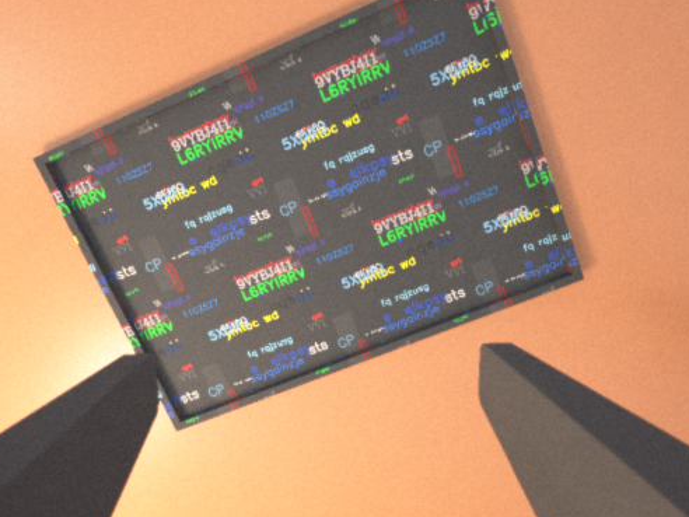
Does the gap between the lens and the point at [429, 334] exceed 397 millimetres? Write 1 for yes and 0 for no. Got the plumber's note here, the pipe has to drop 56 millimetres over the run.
0
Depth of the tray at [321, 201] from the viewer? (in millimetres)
around 324 millimetres
